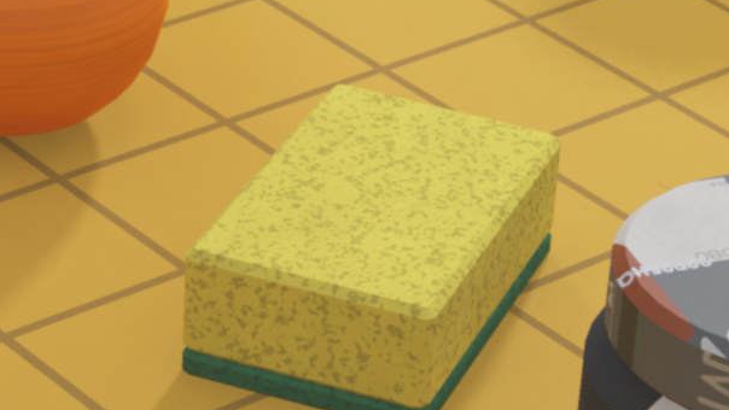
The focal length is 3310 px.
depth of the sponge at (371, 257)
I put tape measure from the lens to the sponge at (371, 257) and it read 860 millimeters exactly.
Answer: The camera is 860 millimeters from the sponge at (371, 257).
